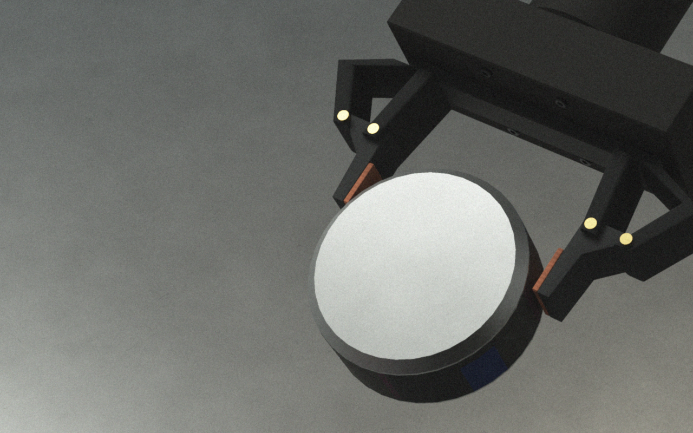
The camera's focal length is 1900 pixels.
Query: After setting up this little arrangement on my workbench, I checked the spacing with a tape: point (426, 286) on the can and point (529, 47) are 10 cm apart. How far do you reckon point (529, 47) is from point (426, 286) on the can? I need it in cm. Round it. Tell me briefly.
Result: 10 cm
